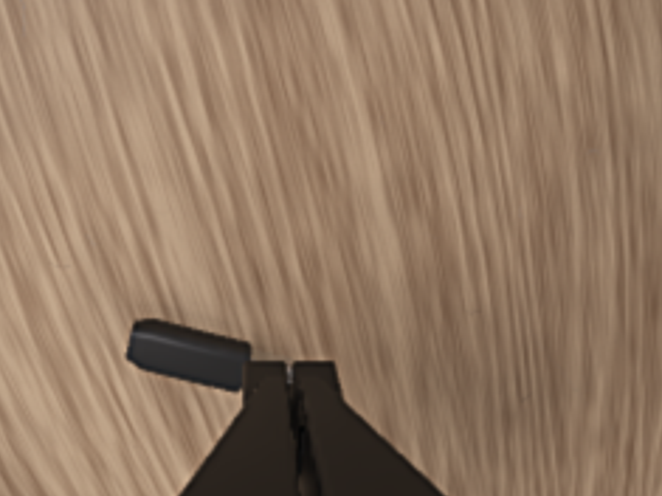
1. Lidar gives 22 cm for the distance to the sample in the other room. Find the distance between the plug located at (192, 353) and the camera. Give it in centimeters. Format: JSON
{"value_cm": 19.5}
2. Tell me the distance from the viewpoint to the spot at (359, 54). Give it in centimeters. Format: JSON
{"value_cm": 18.2}
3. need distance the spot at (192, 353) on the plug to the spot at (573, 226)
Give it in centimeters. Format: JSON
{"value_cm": 13.3}
